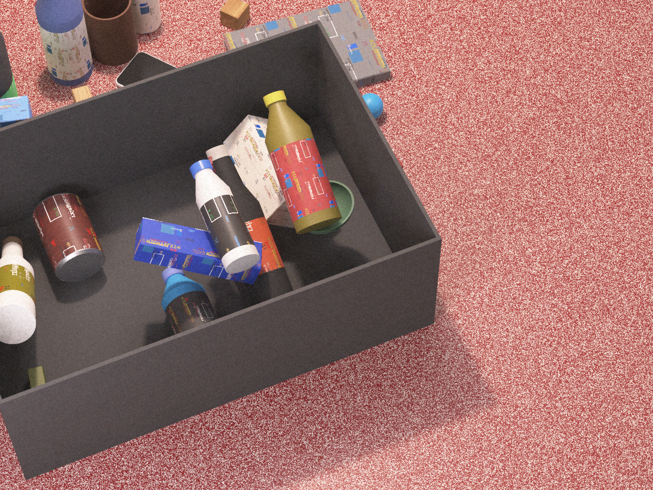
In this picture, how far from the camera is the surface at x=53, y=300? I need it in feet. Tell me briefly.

Around 8.1 feet.

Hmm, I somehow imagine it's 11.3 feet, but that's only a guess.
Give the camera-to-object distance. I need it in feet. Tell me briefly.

About 8.1 feet.

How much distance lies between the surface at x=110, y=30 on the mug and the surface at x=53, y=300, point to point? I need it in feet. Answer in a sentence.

It comes to 1.4 feet.

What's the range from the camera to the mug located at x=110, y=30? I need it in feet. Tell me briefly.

Approximately 8.6 feet.

